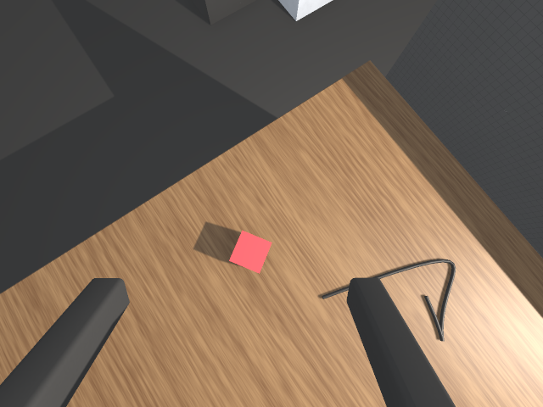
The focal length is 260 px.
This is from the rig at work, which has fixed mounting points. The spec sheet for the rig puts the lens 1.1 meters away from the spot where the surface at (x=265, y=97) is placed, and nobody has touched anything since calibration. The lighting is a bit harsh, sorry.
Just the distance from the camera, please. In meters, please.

1.1

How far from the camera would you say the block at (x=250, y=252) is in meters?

0.323

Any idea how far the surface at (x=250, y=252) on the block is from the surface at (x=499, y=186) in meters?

0.515

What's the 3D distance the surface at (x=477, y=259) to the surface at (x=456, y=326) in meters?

0.098

